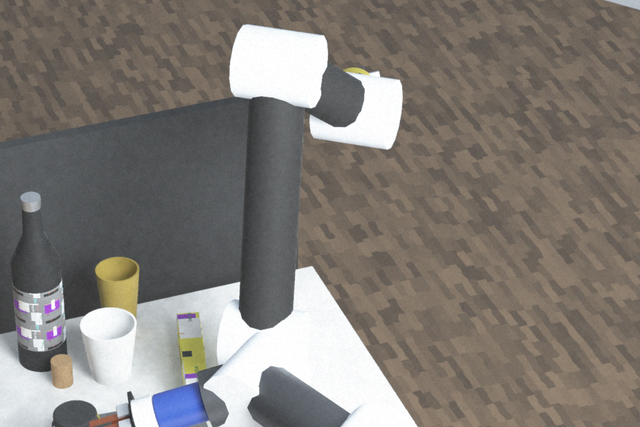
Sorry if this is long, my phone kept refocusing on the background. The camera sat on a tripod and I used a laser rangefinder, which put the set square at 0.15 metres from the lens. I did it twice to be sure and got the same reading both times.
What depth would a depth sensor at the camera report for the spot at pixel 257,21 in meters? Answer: Its depth is about 6.25 metres.
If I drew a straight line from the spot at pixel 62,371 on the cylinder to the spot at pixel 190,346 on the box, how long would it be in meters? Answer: Around 0.2 metres.
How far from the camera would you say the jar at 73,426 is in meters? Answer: 3.58 metres or so.
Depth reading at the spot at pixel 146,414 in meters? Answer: About 3.32 metres.
